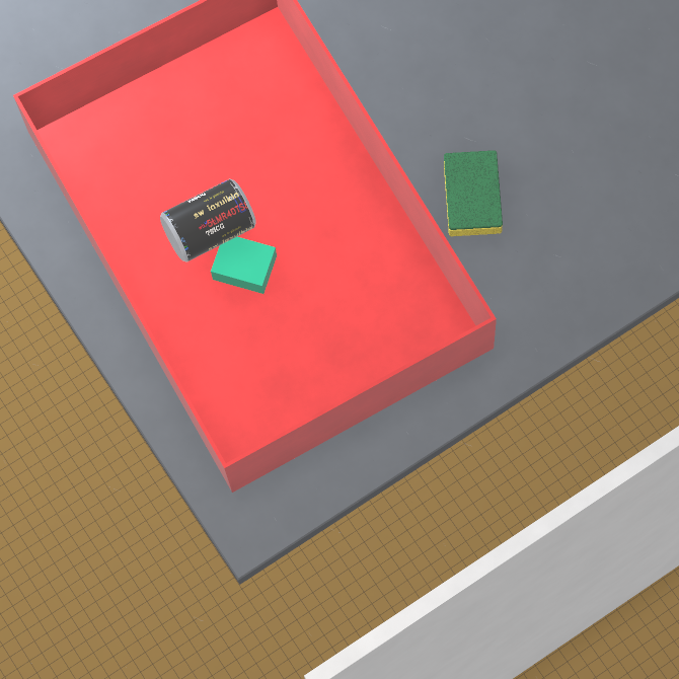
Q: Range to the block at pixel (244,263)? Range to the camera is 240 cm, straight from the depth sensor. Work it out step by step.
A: Depth: about 240.0 cm (your figure)
No estimate is needed, so the answer is 240.0 cm.
